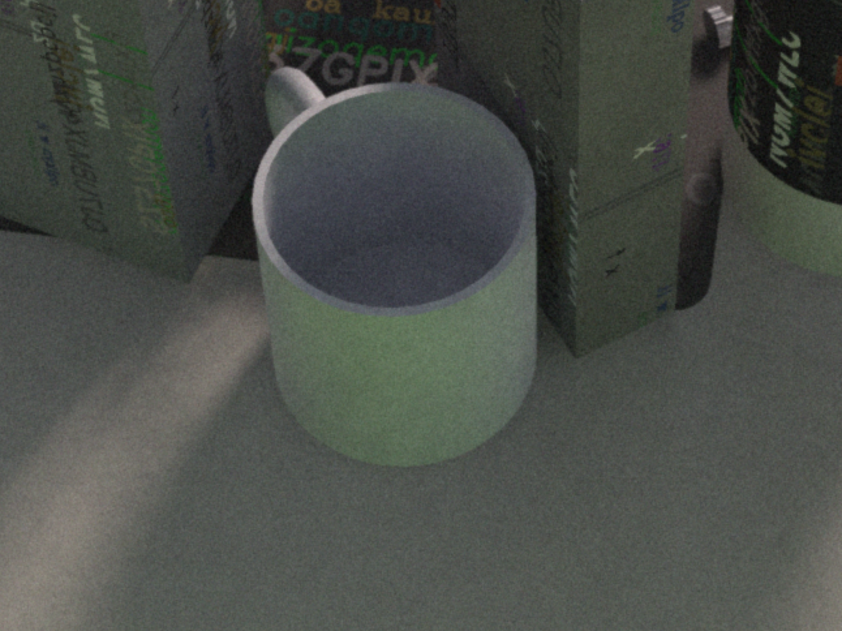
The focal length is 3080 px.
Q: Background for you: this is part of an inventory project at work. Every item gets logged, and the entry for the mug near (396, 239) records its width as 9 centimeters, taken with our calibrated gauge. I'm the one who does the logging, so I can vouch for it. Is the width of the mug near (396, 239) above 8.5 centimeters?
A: Yes
